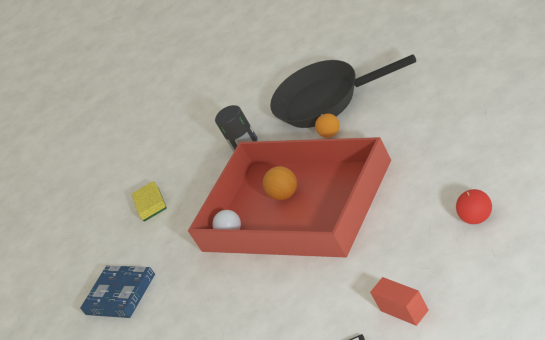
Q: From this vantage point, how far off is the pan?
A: 2.79 m.
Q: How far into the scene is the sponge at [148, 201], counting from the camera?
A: 2.72 m.
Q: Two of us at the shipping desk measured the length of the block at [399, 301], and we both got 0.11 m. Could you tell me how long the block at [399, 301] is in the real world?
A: 0.11 m.
